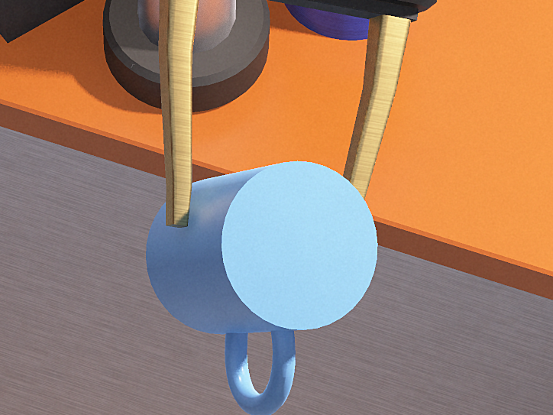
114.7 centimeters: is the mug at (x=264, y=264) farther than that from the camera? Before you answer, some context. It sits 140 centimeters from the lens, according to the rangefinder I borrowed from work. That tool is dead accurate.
Yep.

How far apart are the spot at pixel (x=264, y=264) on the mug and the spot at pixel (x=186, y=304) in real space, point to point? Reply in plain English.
I get 8.8 centimeters.

